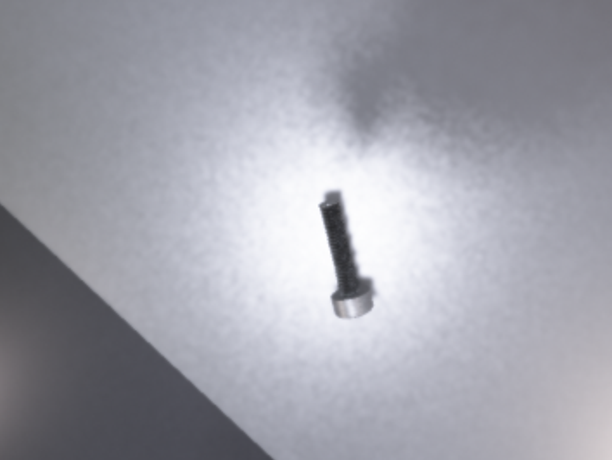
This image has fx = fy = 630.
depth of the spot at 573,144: 12.9 inches
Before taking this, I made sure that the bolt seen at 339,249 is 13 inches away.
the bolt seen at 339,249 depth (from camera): 13 inches
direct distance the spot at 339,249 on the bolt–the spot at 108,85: 5.7 inches
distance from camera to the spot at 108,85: 13.4 inches
